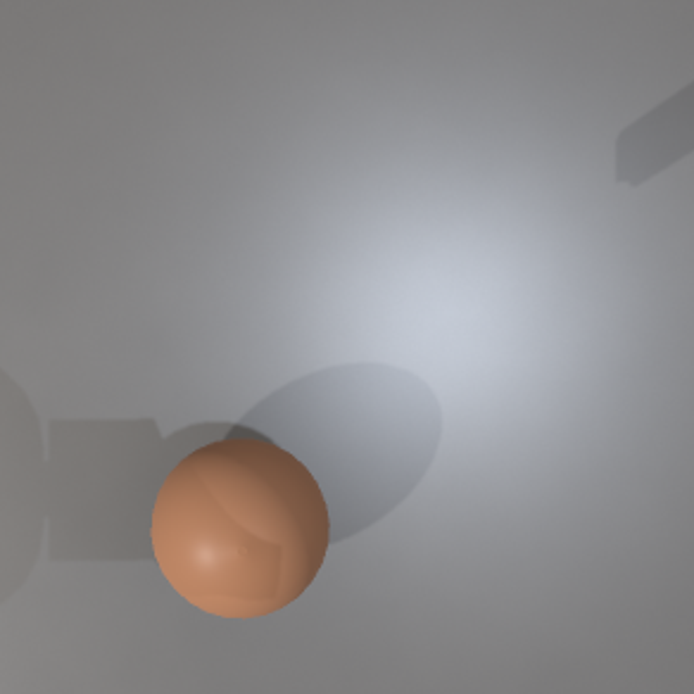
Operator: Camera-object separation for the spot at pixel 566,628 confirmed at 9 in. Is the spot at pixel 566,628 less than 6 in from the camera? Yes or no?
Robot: no
